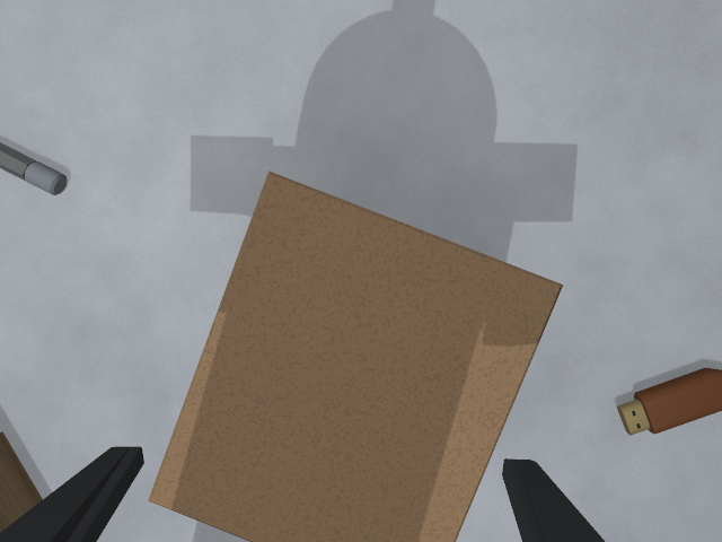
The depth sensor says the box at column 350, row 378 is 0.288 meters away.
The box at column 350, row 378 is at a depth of 0.288 meters.
